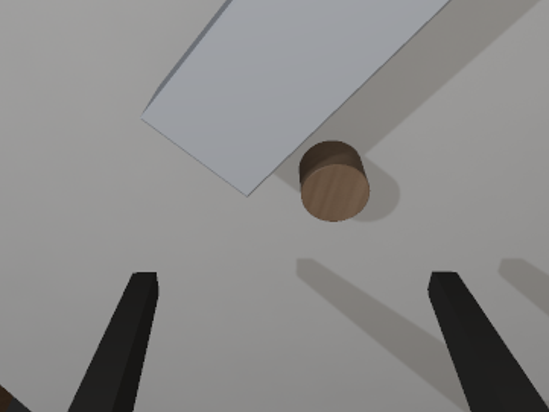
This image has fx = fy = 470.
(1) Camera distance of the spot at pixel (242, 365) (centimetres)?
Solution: 28 cm
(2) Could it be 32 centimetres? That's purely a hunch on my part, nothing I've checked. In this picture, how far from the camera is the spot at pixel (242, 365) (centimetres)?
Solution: 28 cm
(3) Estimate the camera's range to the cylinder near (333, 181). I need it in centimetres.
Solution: 18.4 cm
